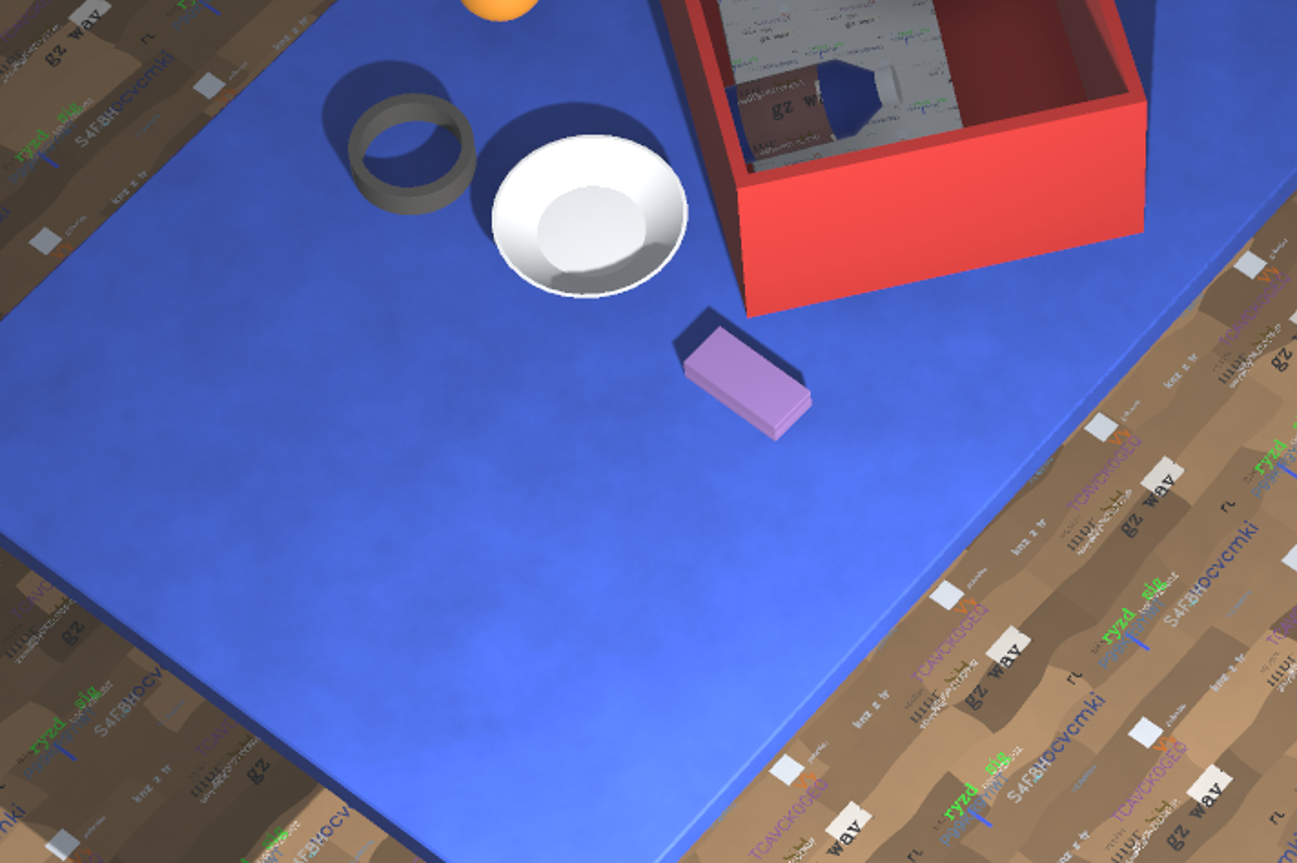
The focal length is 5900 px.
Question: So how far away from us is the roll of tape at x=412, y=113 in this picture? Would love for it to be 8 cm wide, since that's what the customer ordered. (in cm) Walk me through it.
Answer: Actual span ~ 9.3 cm
Edge pixels: (350, 164), (474, 144)
Apparent span = sqrt((474 - 350)**2 + (164 - 144)**2) = 126 px
Depth = focal length * actual span / apparent span = 5900 * 9.3 / 126 = 435.5 cm
